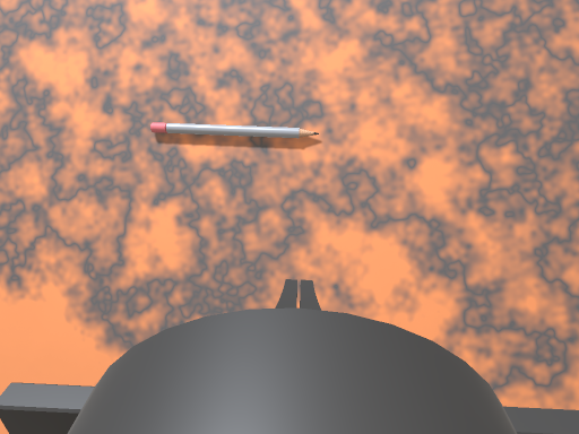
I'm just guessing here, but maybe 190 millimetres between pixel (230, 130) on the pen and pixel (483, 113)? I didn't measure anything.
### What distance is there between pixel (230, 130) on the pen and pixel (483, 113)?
The segment joining pixel (230, 130) on the pen and pixel (483, 113) has a length of 197 millimetres.

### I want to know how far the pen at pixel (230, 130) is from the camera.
The camera sees the pen at pixel (230, 130) at a depth of 285 millimetres.

